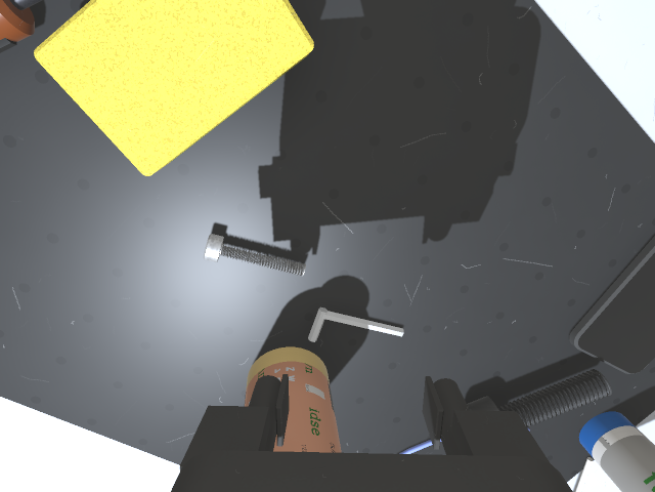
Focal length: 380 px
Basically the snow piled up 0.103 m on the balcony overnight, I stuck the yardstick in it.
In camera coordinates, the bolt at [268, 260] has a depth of 0.223 m.
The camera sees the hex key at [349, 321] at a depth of 0.251 m.
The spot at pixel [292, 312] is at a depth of 0.25 m.
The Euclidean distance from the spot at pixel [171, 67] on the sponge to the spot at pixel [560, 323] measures 0.293 m.
